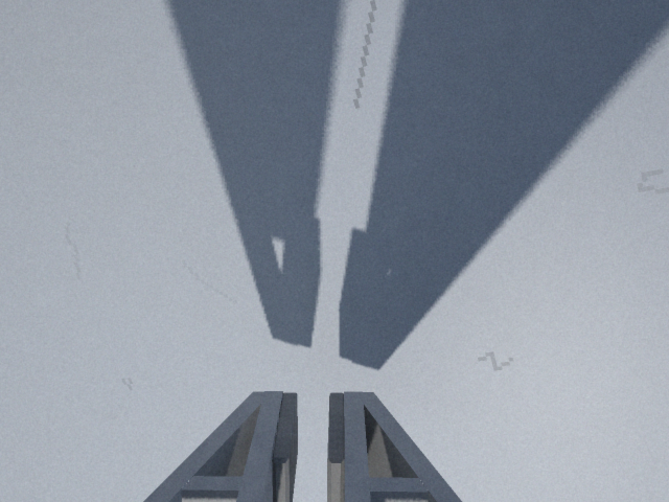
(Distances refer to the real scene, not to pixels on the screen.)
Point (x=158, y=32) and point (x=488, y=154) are 5.3 cm apart.
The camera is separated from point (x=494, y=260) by 10.8 cm.
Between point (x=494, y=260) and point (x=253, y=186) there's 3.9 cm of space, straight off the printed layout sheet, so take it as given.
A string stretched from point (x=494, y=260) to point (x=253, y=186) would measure 3.9 cm.
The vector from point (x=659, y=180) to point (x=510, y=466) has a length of 5.4 cm.
